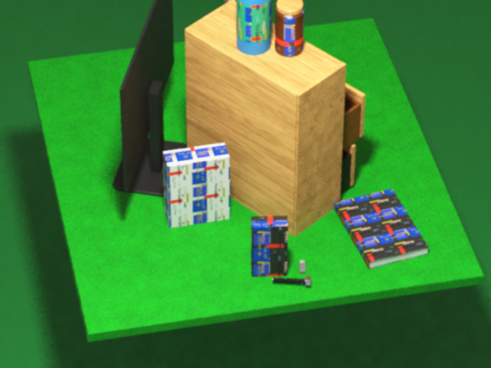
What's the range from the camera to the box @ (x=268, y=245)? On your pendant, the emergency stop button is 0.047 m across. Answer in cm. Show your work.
Physical size ~ 9.0 cm
Endpoints: (251, 246), (287, 246)
Size in pixels = 287 - 251 = 36 px
Focal length ~ 2110 px
Depth = focal length * physical size / size in pixels = 2110 * 9.0 / 36 = 527.5 cm
